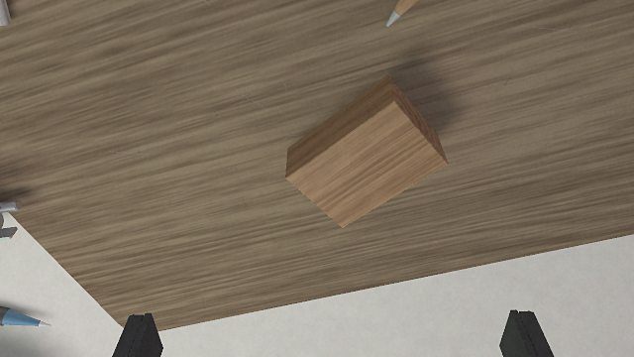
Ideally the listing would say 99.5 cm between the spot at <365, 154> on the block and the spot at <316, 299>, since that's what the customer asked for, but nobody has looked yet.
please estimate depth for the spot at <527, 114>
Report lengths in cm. 18.8 cm
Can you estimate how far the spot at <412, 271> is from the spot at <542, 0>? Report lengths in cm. 14.3 cm
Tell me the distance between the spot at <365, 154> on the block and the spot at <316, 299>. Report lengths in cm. 12.1 cm
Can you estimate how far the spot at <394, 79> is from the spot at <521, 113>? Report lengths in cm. 5.5 cm
